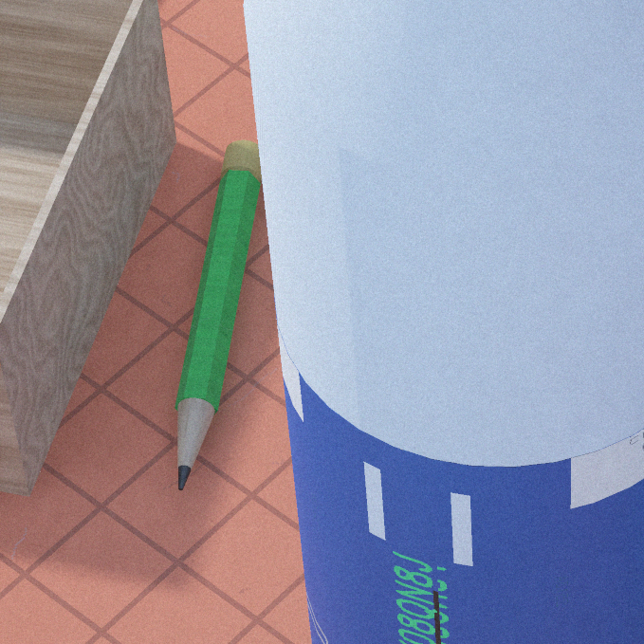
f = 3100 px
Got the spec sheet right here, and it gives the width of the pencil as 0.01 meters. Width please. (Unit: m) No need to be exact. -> 0.01
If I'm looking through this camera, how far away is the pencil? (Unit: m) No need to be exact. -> 0.74
